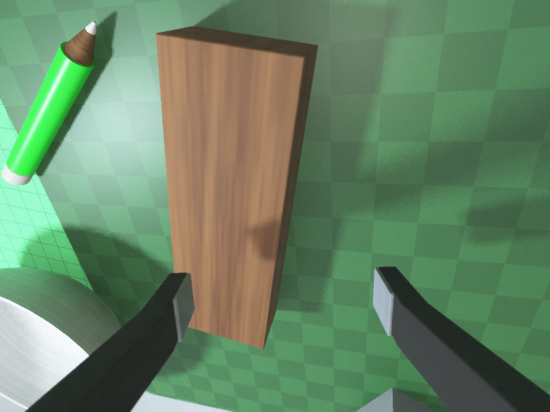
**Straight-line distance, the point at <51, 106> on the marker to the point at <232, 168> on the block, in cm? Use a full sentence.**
The point at <51, 106> on the marker and the point at <232, 168> on the block are 10.4 centimeters apart.

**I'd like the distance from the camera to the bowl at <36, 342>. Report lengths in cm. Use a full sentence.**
The distance from the camera to the bowl at <36, 342> is 30.7 centimeters.

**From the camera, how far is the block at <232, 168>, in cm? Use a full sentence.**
The block at <232, 168> sits 14.8 centimeters from the camera.

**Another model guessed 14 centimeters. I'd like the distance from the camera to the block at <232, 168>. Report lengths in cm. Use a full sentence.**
The block at <232, 168> has a depth from the camera of 14.8 centimeters.

